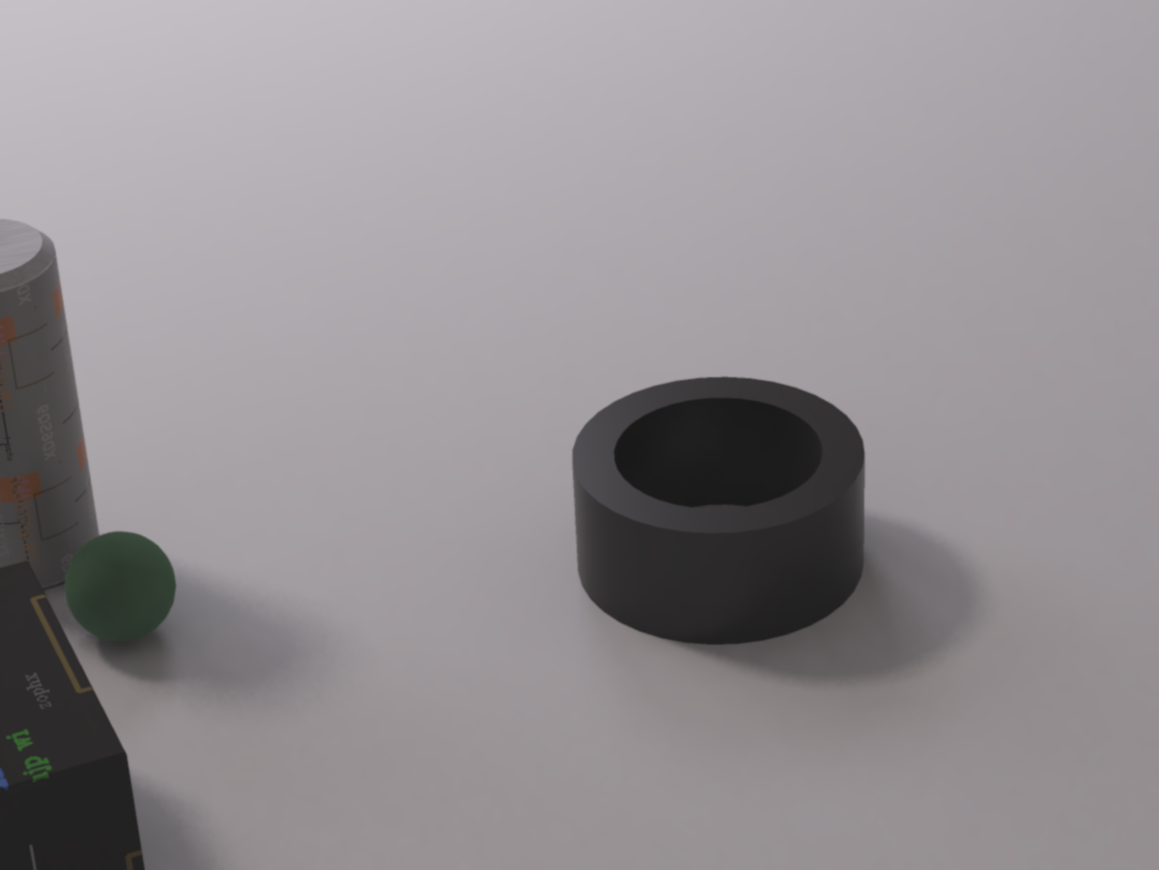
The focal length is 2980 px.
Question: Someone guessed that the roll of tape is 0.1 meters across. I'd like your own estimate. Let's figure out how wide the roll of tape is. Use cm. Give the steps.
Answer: Depth ≈ 107.6 cm
Endpoints: (575, 510), (863, 510)
Size in pixels = 863 − 575 = 288 px
Actual size = depth × size in pixels ÷ focal length = 107.6 × 288 ÷ 2980 = 10.4 cm
